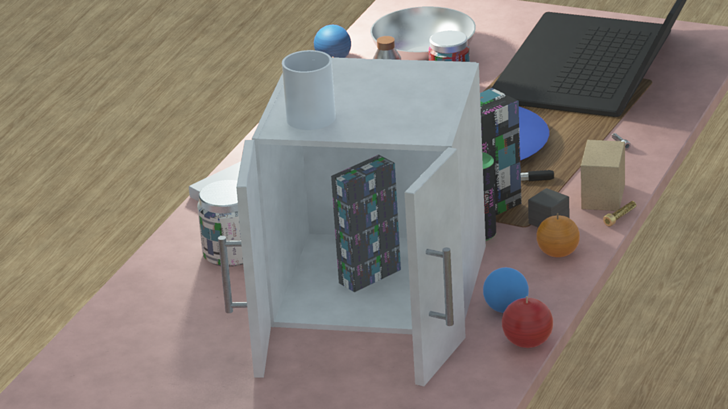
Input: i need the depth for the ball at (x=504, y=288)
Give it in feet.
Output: About 11.7 feet
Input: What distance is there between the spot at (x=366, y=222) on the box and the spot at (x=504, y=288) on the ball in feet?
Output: About 0.8 feet
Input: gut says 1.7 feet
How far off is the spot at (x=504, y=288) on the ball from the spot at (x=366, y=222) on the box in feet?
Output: About 0.8 feet
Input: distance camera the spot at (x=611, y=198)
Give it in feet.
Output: About 12.6 feet
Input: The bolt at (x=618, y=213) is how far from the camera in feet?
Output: About 12.5 feet
